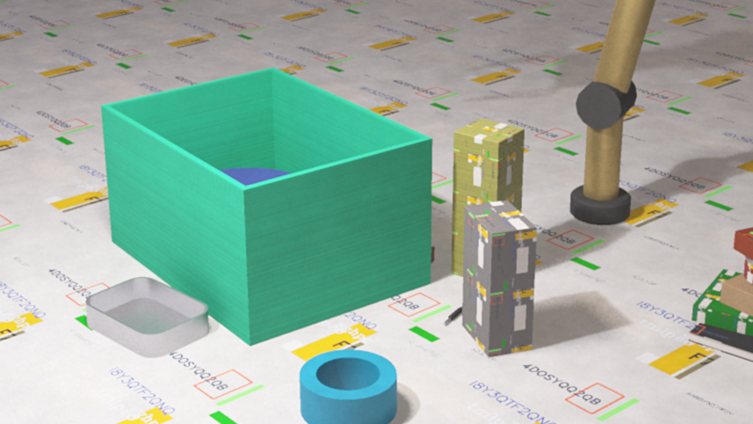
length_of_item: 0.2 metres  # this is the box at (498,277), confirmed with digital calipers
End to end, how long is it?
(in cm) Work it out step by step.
Real size ≈ 20.0 cm (from the question)
So the length is 20.0 cm.
